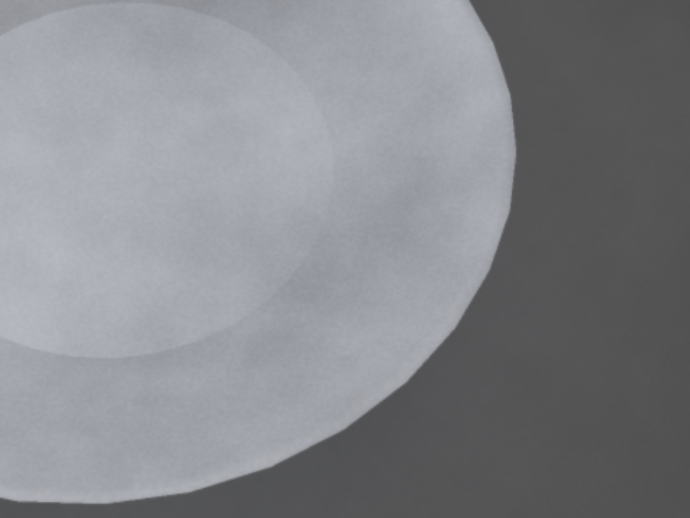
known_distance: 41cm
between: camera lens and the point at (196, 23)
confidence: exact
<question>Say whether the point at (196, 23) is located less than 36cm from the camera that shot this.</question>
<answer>No</answer>
